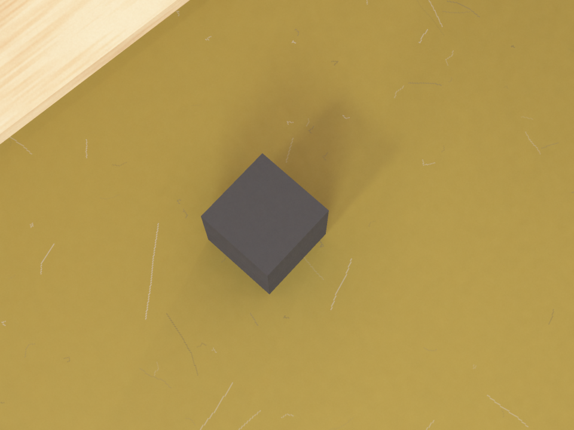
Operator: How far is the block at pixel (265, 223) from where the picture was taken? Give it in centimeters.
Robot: about 28.8 cm
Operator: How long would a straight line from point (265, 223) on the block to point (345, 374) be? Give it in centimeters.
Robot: about 5.5 cm
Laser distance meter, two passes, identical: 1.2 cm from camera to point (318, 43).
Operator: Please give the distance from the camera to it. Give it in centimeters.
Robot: I think there's been a mix-up: it looks like 33.4 cm, not 1.2 cm.
